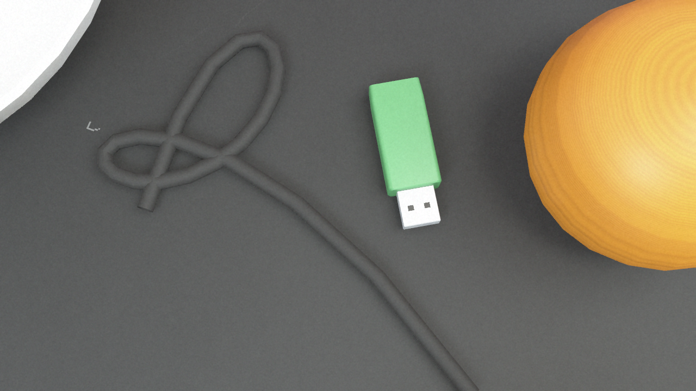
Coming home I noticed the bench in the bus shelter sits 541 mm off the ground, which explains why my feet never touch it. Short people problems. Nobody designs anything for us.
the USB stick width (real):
18 mm.
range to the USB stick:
253 mm.
